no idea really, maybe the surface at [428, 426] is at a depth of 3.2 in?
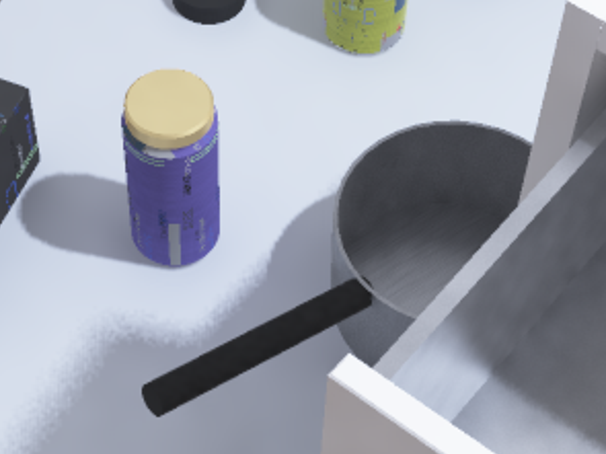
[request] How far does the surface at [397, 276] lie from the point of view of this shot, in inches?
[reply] 47.7
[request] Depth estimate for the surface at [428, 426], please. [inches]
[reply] 22.7
